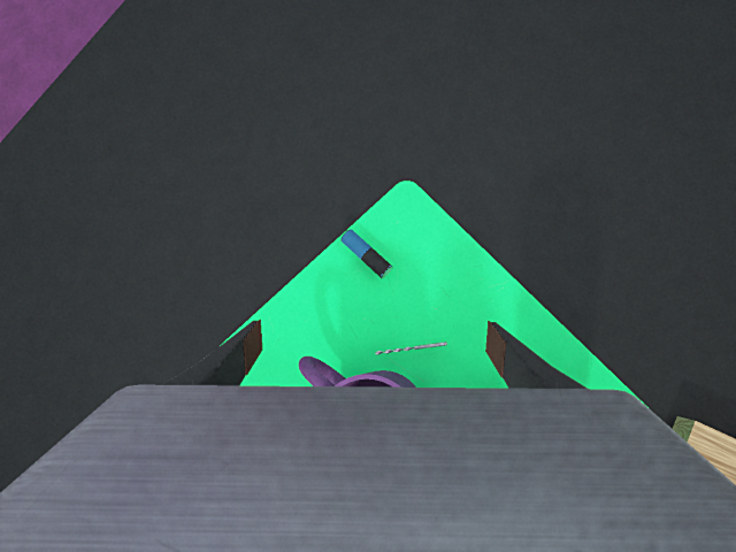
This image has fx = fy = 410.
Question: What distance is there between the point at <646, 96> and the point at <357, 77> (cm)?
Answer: 25.6 centimeters.

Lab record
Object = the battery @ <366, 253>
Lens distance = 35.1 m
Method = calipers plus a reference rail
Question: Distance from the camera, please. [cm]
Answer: I think there's been a mix-up: it looks like 35.1 centimeters, not 35.1 m.

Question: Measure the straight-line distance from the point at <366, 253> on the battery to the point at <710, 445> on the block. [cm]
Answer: 27.6 centimeters.

